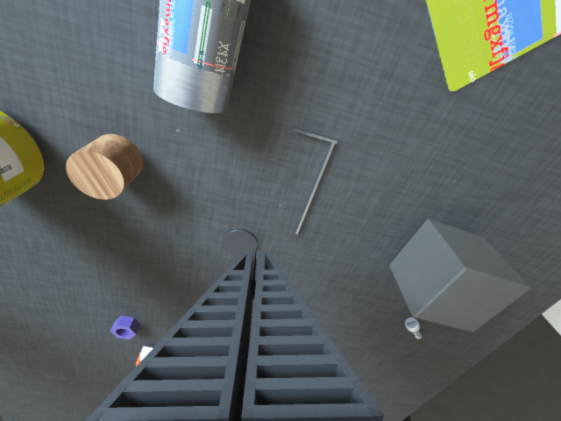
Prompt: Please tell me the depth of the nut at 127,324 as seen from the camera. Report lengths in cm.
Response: Approx. 24.3 cm

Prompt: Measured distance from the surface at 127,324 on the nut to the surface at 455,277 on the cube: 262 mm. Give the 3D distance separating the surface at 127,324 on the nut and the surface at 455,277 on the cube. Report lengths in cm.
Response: 26.2 cm

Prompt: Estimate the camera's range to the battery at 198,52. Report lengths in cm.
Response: Approx. 10.6 cm

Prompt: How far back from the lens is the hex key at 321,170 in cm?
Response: Approx. 16.8 cm

